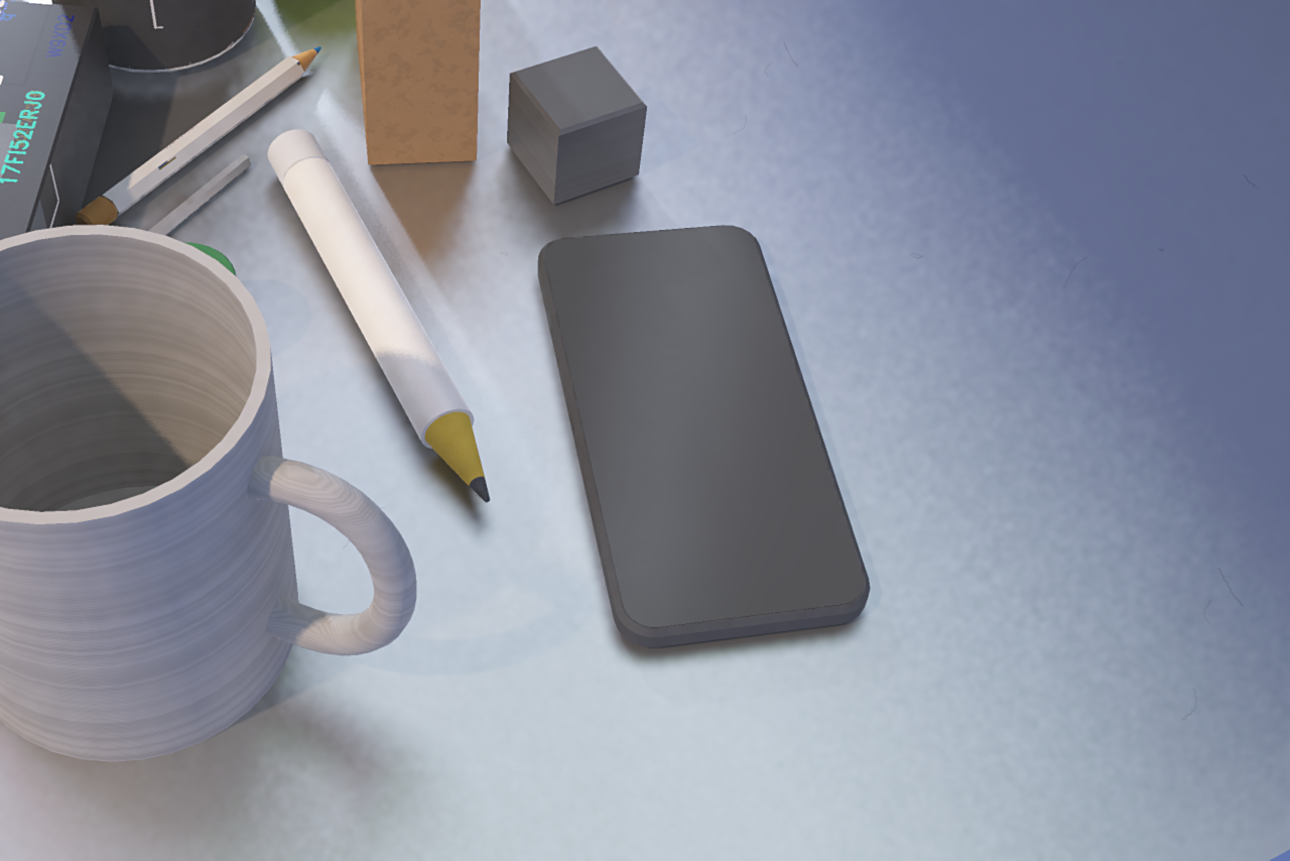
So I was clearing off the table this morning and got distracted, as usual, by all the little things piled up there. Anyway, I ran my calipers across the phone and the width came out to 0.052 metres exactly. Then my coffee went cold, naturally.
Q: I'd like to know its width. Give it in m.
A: No need to estimate: it's 0.052 m.
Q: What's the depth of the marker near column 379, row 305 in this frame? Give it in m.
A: 0.378 m from the camera.
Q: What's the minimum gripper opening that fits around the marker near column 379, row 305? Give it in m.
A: 0.012 m
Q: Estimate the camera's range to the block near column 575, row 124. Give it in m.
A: 0.402 m from the camera.
